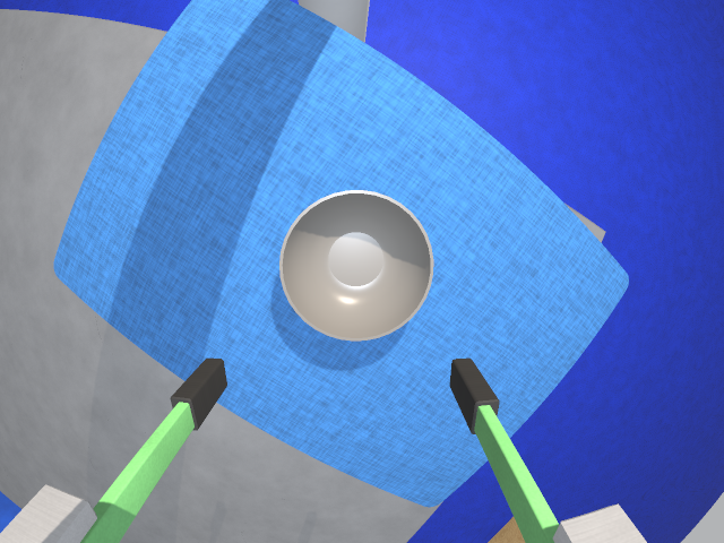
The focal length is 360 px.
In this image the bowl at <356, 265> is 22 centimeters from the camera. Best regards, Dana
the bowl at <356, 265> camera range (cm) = 22
